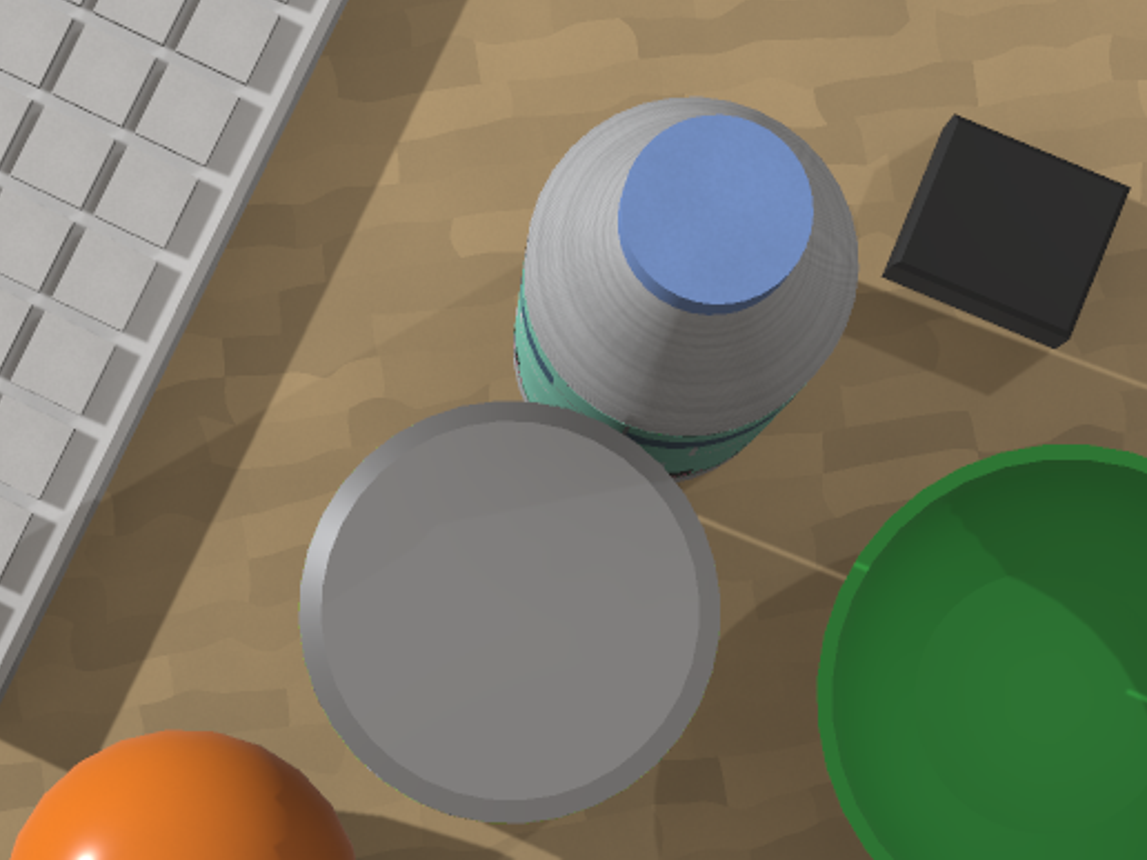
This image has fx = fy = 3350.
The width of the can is 73 mm.
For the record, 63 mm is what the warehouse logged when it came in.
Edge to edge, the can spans 63 mm.
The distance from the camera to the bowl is 595 mm.
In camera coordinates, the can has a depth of 503 mm.
